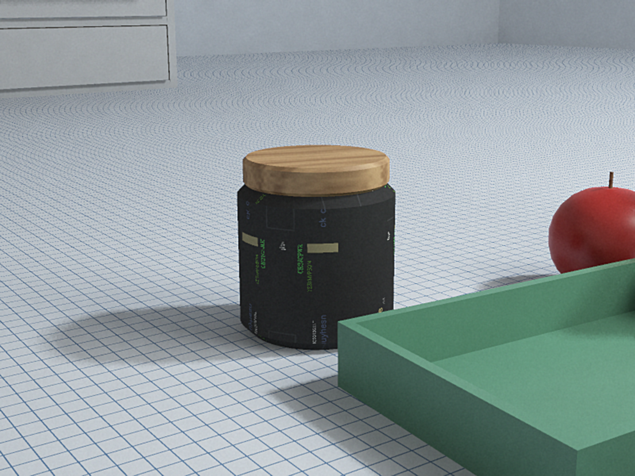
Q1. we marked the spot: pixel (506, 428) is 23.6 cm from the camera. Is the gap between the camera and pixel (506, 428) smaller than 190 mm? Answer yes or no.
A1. no

